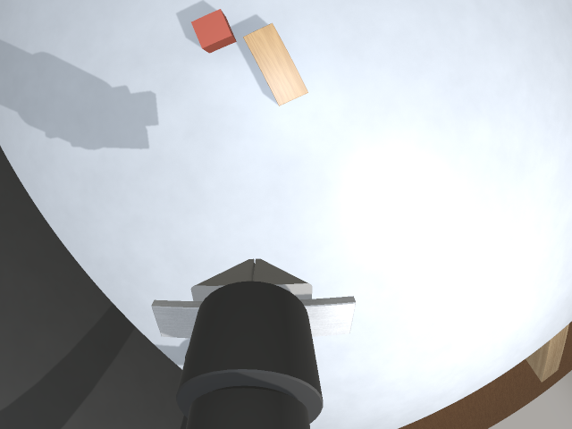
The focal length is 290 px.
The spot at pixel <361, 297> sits 0.384 m from the camera.
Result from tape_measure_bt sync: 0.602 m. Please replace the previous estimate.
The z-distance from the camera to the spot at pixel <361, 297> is 0.602 m.
